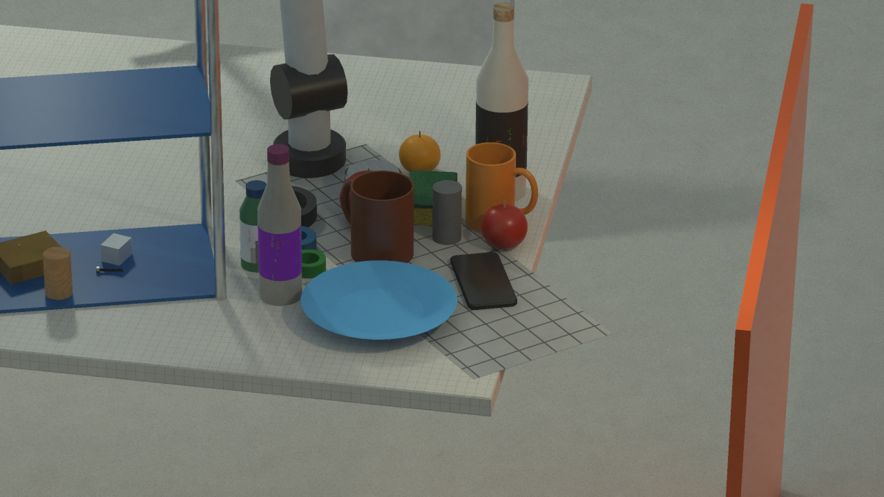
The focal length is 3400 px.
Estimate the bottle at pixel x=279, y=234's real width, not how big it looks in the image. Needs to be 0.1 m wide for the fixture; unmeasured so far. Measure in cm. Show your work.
Distance ≈ 467.5 cm
Edge pixels: (257, 225), (300, 224)
Span in pixels = √((300 - 257)² + (225 - 224)²) = 43 px
Physical span = distance · span in pixels / focal length = 467.5 · 43 / 3400 = 5.9 cm
